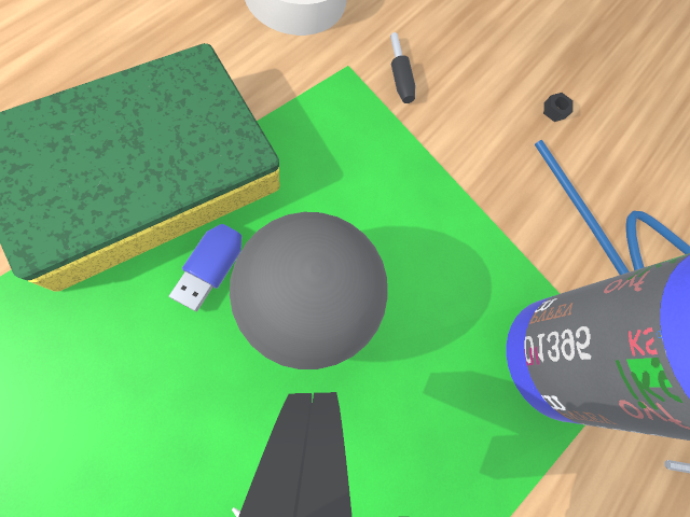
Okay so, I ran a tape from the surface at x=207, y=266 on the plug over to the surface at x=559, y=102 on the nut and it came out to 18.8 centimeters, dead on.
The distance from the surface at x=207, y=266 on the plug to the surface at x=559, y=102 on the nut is 18.8 centimeters.
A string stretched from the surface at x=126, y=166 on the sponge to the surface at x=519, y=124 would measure 17.7 centimeters.
